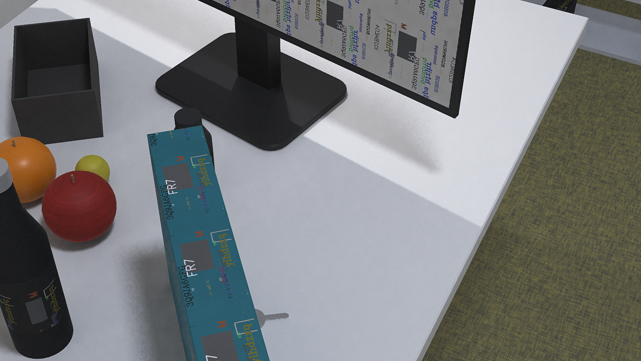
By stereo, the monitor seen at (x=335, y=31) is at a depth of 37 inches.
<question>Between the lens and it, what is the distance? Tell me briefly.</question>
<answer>37 inches from the camera.</answer>
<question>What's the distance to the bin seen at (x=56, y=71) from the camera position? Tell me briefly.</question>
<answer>44 inches.</answer>
